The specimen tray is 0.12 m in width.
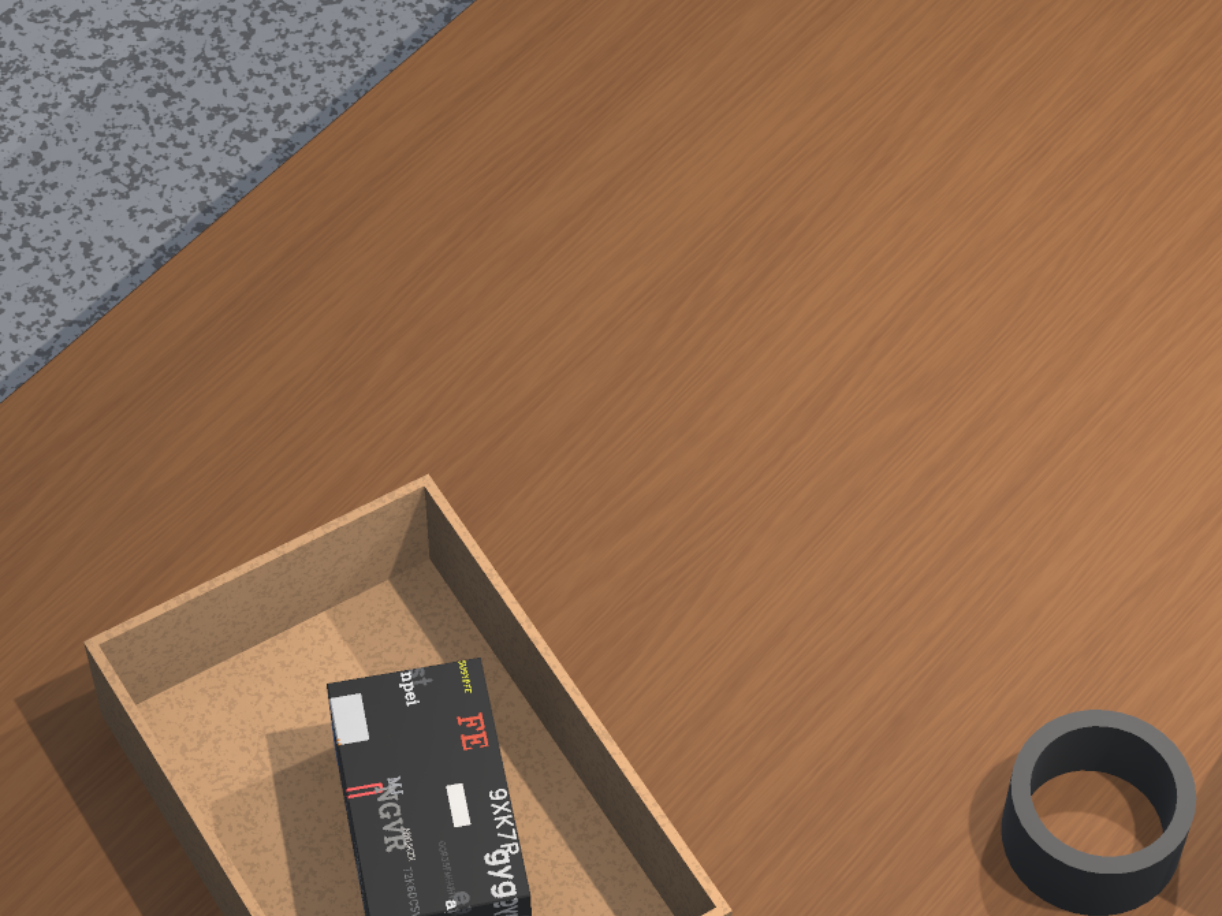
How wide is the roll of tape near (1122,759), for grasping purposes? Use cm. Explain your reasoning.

Distance: about 168.0 cm
Opposite edges: (1009, 783), (1184, 841)
Size in pixels = sqrt((1184 - 1009)^2 + (841 - 783)^2) = 184 px
Focal length: about 3280 px
Actual size = distance * size in pixels / focal length = 168.0 * 184 / 3280 = 9.4 cm
